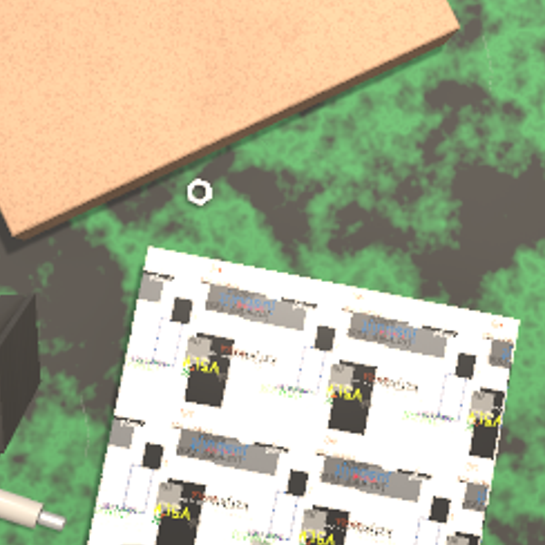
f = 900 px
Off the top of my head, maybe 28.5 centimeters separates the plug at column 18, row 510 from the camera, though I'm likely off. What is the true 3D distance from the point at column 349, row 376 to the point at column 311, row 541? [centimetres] Somewhere around 6.6 centimeters.
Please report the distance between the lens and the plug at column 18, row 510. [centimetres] Its depth is about 36 centimeters.
